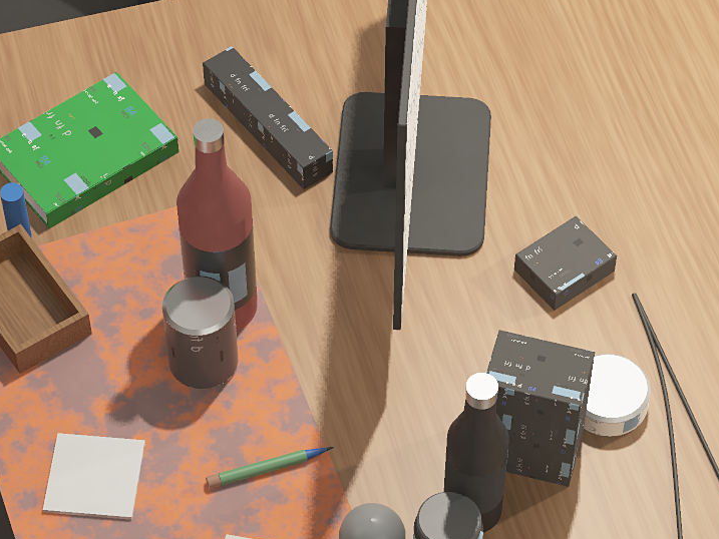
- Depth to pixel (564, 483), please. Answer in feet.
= 7.9
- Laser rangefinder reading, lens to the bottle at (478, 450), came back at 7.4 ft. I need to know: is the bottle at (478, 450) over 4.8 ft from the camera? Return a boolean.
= True
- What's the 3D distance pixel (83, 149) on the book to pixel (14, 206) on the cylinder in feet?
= 0.4
